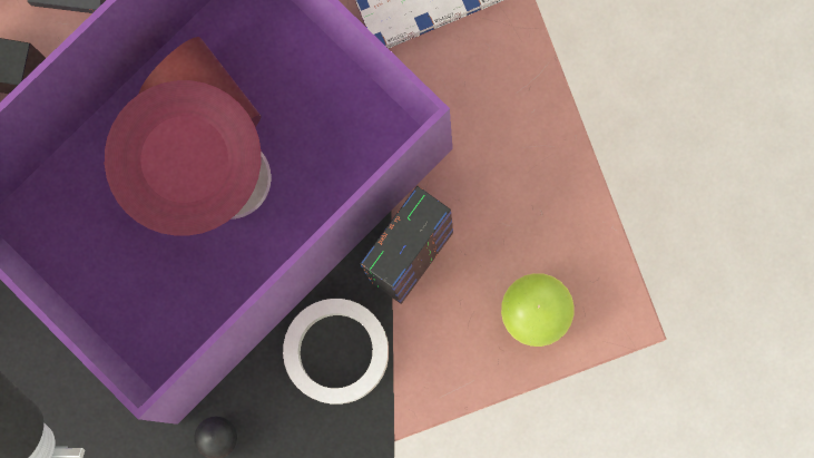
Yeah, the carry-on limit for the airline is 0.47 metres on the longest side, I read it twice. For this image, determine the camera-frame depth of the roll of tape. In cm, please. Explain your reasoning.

Real size ~ 10.6 cm
Edges: (283, 351), (388, 351)
Size in the image = 388 - 283 = 105 px
Focal length ~ 1820 px
Distance = focal length * real size / size in the image = 1820 * 10.6 / 105 = 183.7 cm
